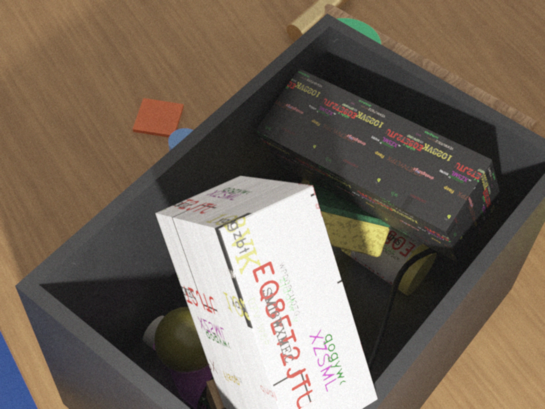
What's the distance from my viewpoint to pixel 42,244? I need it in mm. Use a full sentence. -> The distance between the lens and pixel 42,244 is 943 mm.
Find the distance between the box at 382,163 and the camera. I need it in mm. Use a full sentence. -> The scene depth at the box at 382,163 is 748 mm.
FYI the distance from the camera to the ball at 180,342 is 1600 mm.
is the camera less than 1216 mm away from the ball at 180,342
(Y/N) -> N
